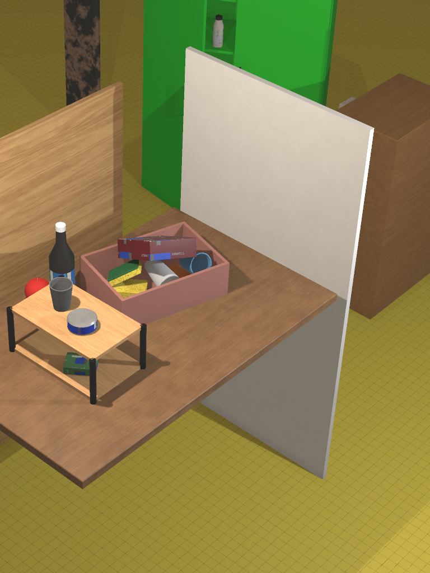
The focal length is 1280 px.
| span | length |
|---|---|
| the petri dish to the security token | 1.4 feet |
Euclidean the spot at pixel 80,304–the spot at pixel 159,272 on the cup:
1.1 feet
